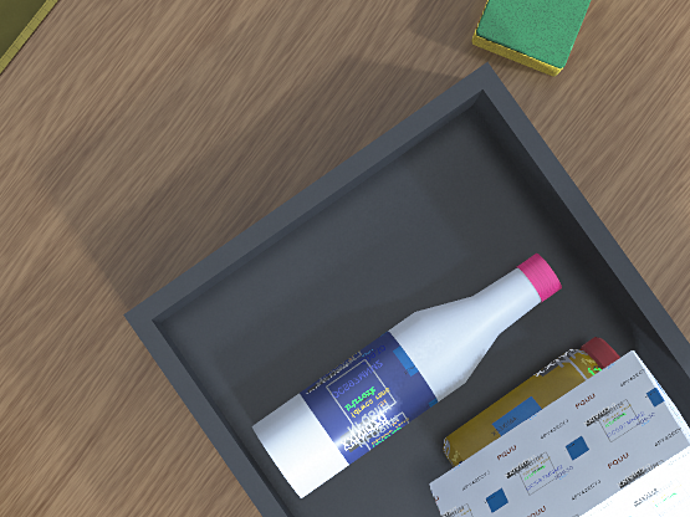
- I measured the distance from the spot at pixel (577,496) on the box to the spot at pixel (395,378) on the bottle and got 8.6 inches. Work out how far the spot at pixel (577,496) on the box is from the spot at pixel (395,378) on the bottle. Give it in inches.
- That's given as 8.6 inches.
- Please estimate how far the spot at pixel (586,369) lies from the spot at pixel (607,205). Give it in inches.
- 7.1 inches
